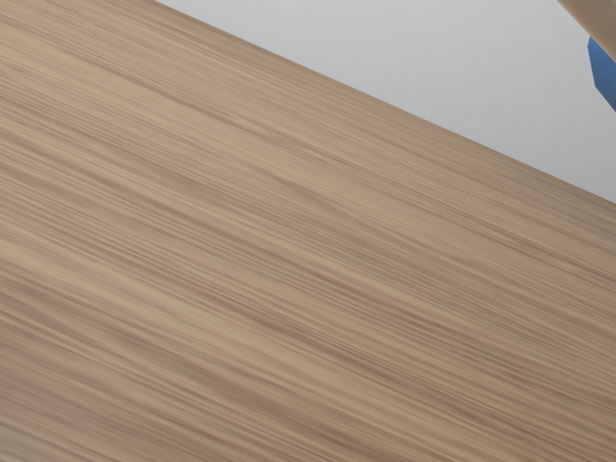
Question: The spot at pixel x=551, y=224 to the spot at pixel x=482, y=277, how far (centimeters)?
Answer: ~54 centimeters.

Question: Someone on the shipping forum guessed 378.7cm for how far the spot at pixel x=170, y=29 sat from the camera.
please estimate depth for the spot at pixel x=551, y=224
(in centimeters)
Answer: ~148.4 centimeters.

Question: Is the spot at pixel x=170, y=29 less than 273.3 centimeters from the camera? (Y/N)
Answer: Y.

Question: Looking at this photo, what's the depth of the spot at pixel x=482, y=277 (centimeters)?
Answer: ~101 centimeters.

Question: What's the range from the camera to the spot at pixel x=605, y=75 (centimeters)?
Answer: ~24.6 centimeters.

